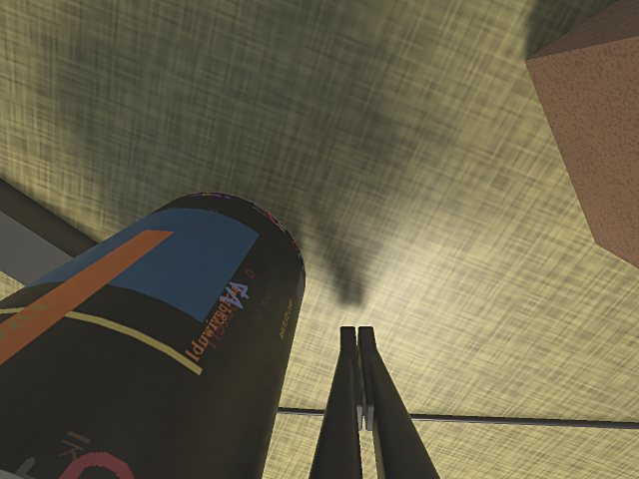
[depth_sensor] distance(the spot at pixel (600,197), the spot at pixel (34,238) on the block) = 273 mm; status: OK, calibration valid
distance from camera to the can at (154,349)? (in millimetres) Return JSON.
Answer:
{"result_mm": 73}
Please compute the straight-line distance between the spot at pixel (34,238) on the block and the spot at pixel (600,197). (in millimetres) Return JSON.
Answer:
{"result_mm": 273}
